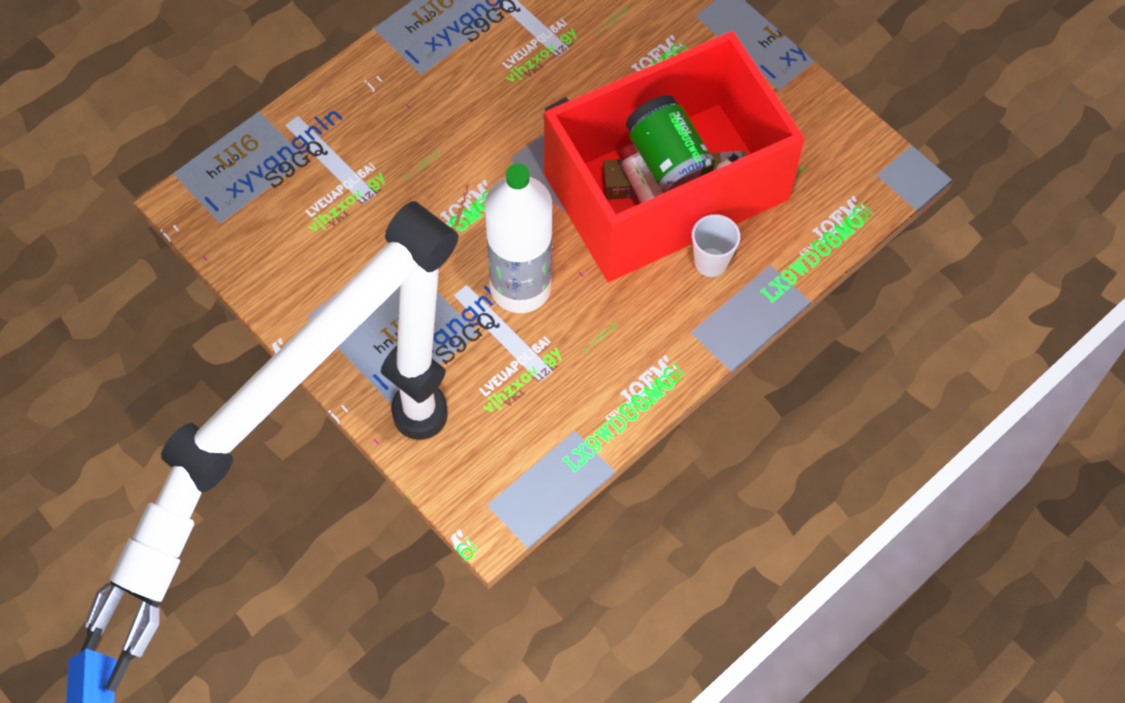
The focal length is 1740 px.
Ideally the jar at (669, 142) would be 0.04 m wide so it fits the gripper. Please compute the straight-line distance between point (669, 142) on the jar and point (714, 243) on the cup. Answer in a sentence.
Taking depth into account, point (669, 142) on the jar and point (714, 243) on the cup are 0.19 m apart.
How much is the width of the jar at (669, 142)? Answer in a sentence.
Width-wise, the jar at (669, 142) comes in at 0.08 m.
